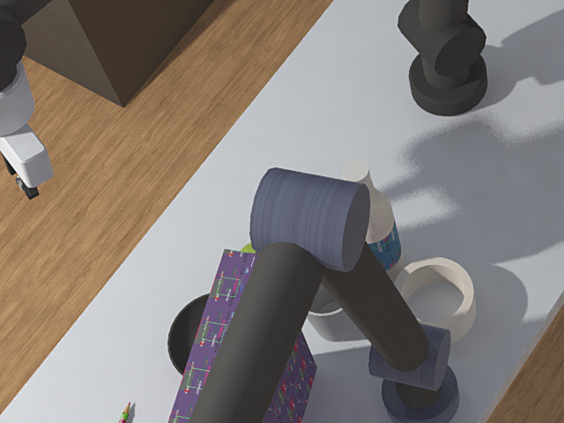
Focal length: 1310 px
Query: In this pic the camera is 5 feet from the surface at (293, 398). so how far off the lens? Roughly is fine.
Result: 5 feet
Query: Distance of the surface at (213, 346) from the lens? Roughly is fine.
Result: around 4 feet
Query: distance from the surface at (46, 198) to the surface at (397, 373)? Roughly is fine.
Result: around 4 feet
